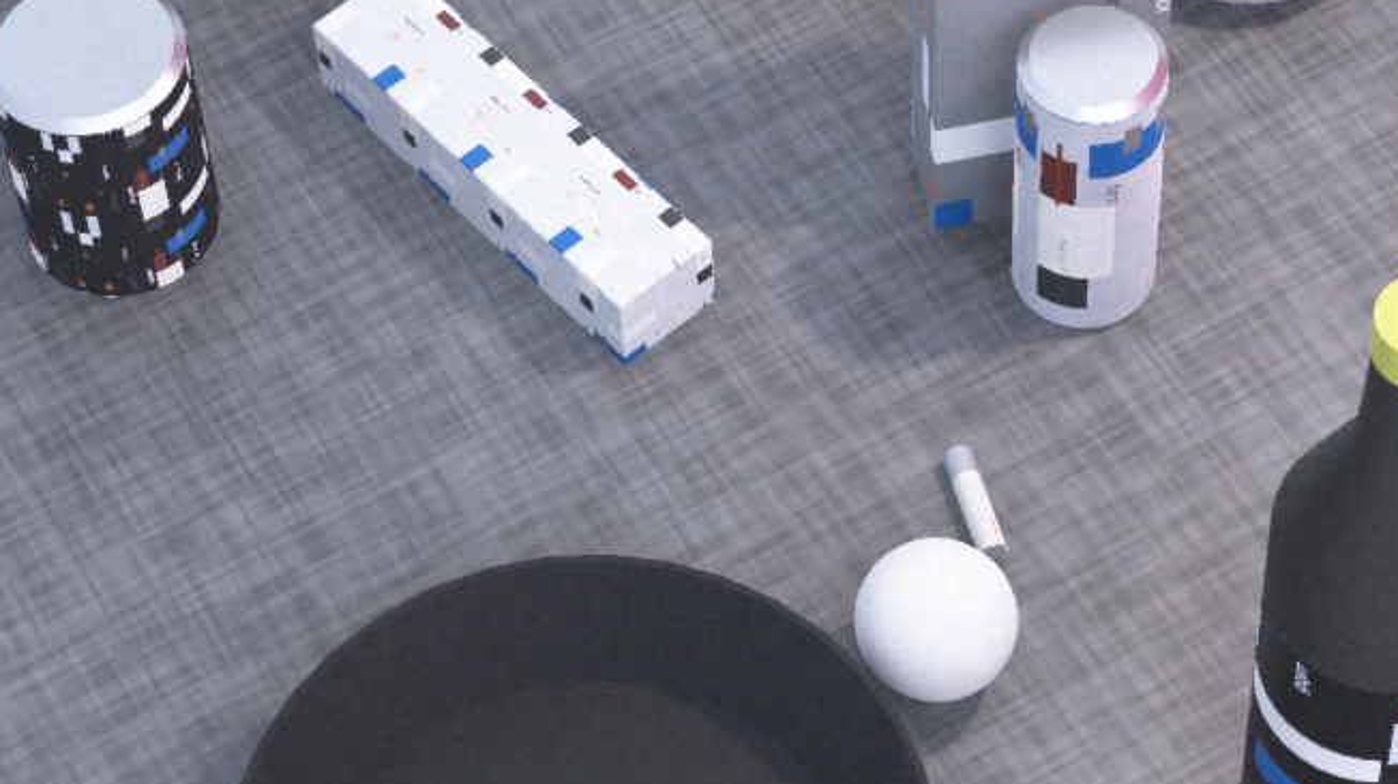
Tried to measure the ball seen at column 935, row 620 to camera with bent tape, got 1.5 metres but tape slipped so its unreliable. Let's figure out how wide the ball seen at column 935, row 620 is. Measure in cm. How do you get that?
Depth: about 158.2 cm
Edges: (865, 655), (1007, 584)
Size in pixels = sqrt((1007 - 865)^2 + (655 - 584)^2) = 159 px
Focal length: about 4600 px
Actual size = depth * size in pixels / focal length = 158.2 * 159 / 4600 = 5.5 cm
